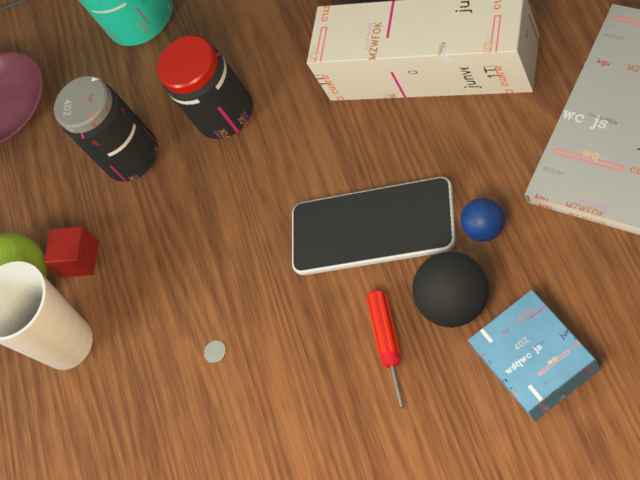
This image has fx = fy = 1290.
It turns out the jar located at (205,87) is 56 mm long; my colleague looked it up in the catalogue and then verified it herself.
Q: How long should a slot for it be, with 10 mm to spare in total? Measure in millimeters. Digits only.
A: 66
